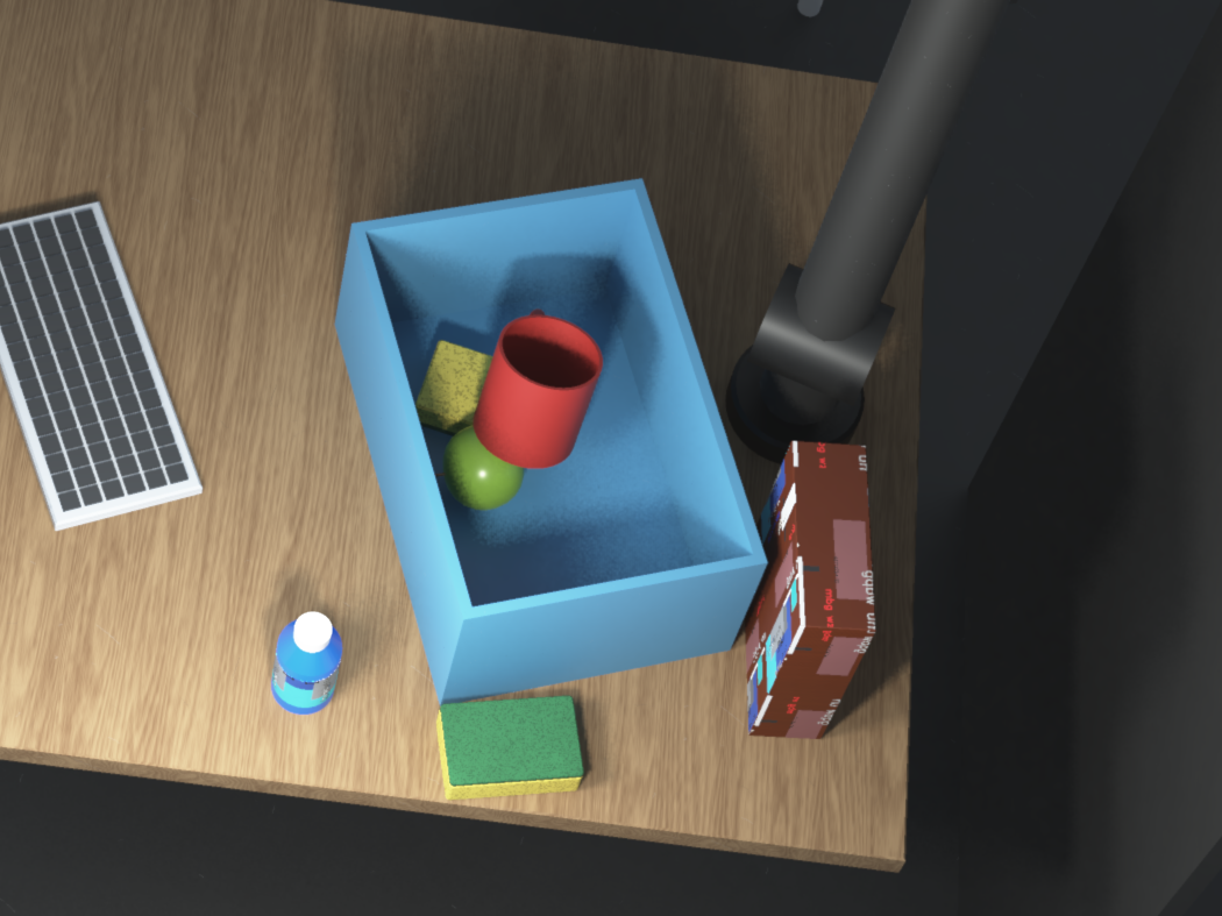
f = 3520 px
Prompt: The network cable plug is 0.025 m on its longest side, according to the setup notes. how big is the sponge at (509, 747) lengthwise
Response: Around 0.12 m, longest side.

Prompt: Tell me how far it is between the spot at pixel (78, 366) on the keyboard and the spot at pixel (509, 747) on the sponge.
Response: It comes to 0.51 m.

